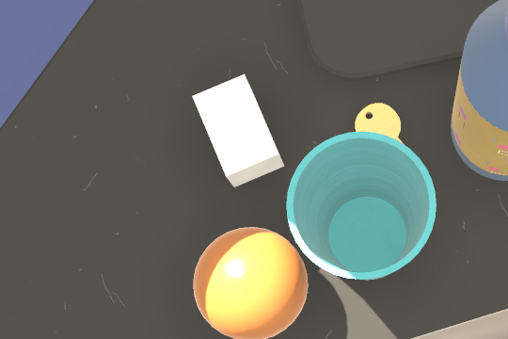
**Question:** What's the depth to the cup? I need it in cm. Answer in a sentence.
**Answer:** The depth is 61.6 cm.

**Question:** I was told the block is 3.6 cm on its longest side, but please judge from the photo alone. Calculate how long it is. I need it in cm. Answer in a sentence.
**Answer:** It comes to about 5.1 cm.

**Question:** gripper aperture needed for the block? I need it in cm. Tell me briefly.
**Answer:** Roughly 2.9 cm.

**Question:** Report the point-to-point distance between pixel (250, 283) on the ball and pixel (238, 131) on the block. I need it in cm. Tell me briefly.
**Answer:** roughly 8.5 cm

